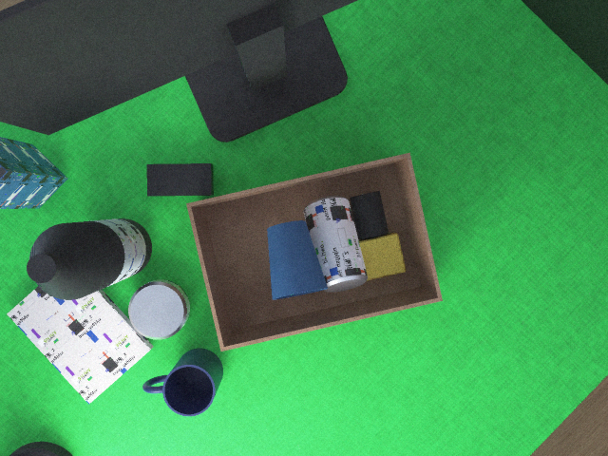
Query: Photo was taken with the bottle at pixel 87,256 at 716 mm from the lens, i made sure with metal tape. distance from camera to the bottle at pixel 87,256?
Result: 716 mm
